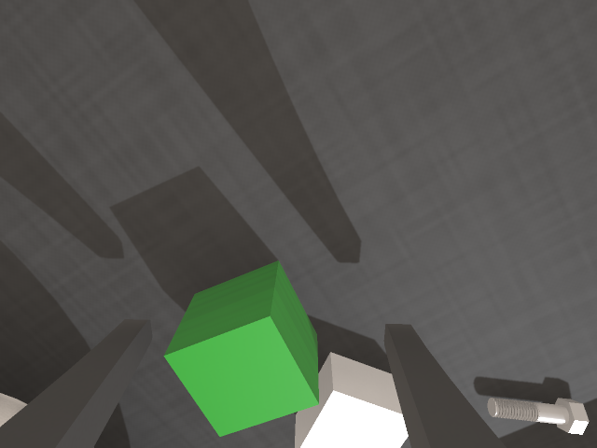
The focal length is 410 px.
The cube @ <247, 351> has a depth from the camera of 9.8 centimeters.
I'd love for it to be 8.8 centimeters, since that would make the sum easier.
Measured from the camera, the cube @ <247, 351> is 9.8 centimeters away.
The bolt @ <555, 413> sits 13.1 centimeters from the camera.
